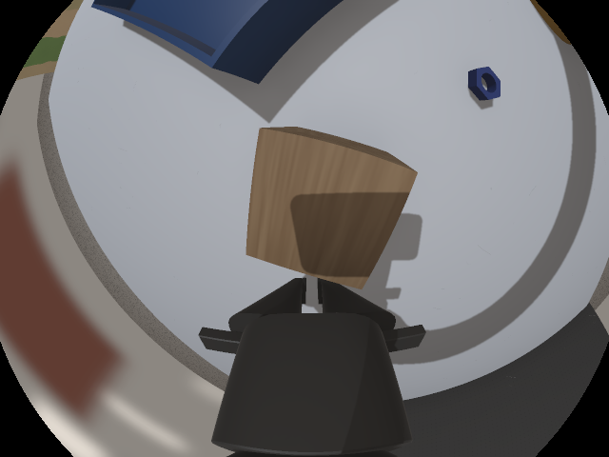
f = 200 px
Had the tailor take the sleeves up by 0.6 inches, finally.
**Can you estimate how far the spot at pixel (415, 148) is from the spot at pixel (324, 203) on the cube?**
2.9 inches

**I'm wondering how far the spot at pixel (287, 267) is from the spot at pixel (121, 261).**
13.5 inches

